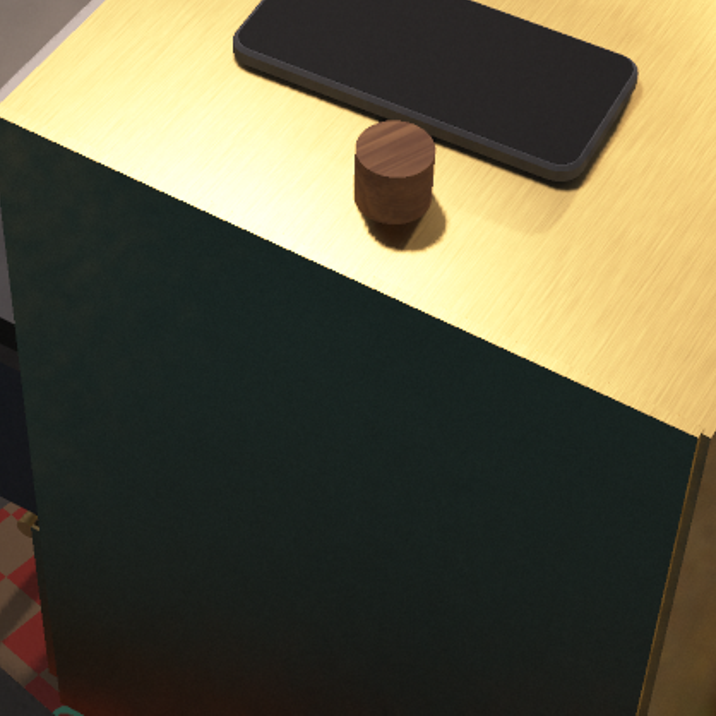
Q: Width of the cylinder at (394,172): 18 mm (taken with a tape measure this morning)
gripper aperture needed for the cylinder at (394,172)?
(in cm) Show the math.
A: Real span = 1.8 cm, as given
No estimate is needed, so the answer is 1.8 cm.
